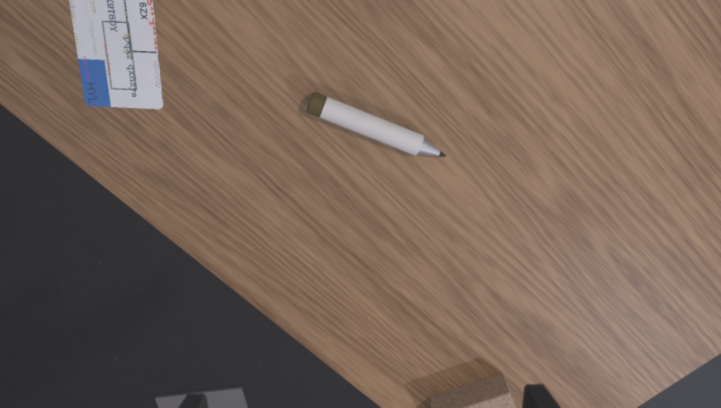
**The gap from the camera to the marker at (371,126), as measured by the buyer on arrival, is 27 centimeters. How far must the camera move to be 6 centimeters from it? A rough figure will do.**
21 centimeters

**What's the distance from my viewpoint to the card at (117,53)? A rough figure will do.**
About 27 centimeters

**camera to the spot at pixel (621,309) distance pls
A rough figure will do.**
About 32 centimeters

